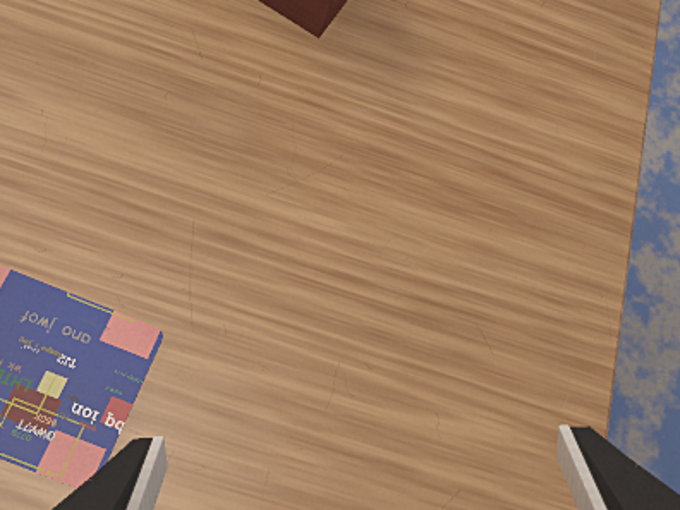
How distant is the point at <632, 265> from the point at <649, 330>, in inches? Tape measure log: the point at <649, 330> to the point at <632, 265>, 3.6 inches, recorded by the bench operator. 3.6 inches
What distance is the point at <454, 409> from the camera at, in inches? approx. 11 inches
